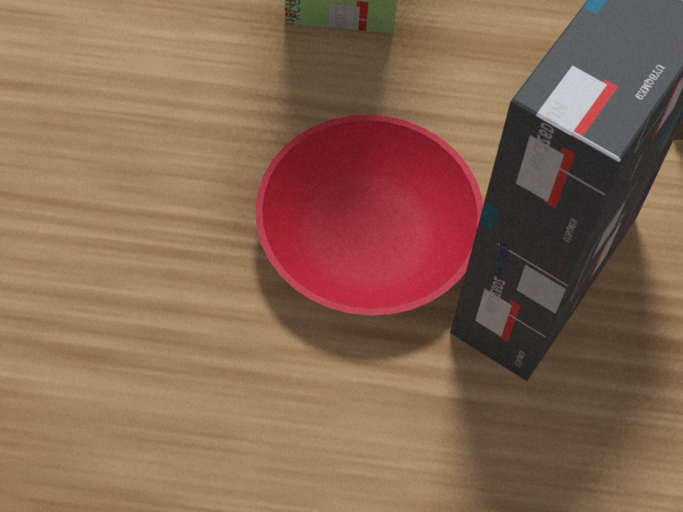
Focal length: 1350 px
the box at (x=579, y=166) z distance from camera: 43cm
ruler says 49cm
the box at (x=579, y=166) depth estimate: 49cm
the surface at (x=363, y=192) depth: 70cm
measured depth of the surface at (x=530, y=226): 54cm
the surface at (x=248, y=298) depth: 67cm
